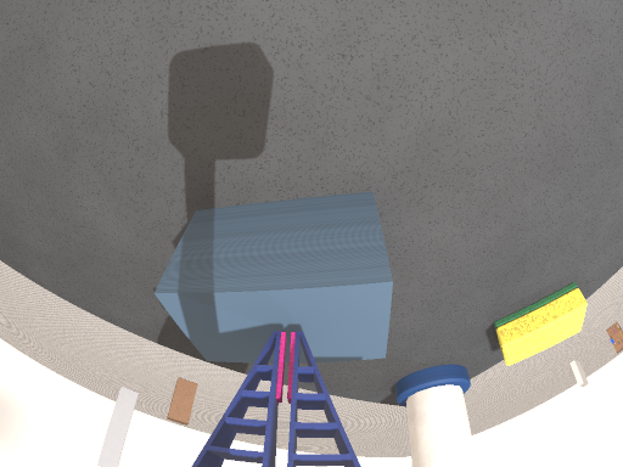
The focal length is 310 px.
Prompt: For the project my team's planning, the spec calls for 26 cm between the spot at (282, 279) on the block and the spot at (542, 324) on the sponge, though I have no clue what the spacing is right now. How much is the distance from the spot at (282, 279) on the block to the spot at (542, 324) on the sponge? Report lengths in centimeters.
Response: 23.2 cm

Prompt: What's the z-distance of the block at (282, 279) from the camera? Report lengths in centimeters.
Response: 11.8 cm

